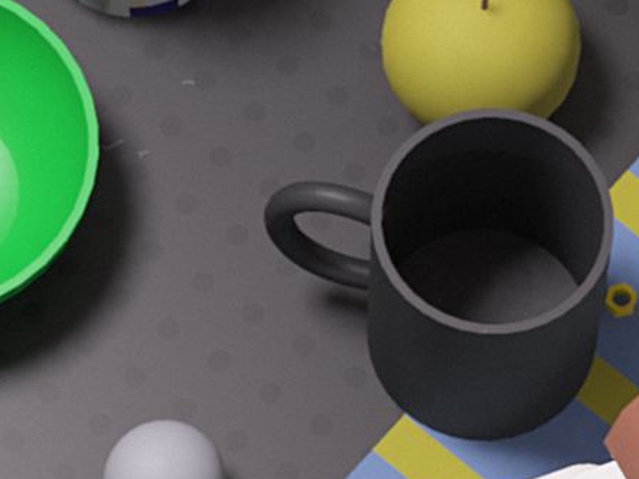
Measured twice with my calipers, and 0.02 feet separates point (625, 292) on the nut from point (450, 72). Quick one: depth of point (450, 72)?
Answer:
Maybe 5.7 feet.
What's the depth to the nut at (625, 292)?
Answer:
It's about 5.8 feet away.
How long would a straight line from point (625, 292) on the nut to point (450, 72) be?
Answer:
It looks closer to 0.3 feet, so I'd double-check that 0.02 feet.
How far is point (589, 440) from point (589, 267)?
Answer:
Roughly 0.2 feet in a straight line.
